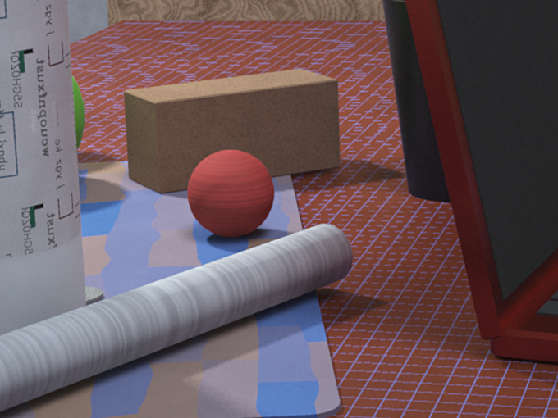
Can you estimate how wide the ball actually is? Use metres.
0.039 metres.
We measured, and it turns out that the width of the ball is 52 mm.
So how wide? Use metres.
0.052 metres.
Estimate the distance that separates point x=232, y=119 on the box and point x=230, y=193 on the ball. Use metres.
0.166 metres.
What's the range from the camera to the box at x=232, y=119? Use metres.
1.284 metres.
